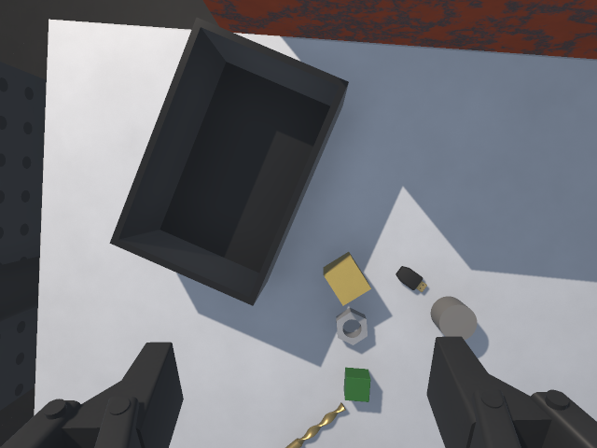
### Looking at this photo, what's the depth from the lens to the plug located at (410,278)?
35.7 cm

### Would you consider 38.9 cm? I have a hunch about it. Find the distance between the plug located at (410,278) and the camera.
35.7 cm

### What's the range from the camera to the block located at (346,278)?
33.3 cm

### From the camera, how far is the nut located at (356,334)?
36.2 cm

